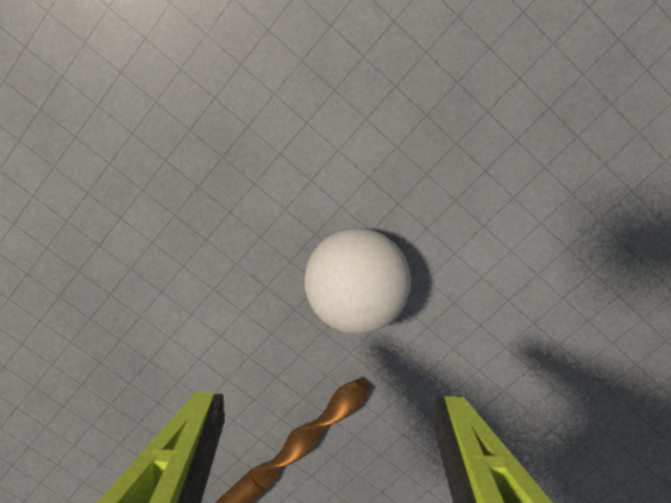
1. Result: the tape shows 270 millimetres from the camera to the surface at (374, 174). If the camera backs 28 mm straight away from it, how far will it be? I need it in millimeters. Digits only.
298
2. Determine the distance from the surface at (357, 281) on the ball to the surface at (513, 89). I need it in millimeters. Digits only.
108
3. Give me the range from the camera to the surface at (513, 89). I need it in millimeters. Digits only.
255
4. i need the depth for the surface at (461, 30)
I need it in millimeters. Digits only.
247
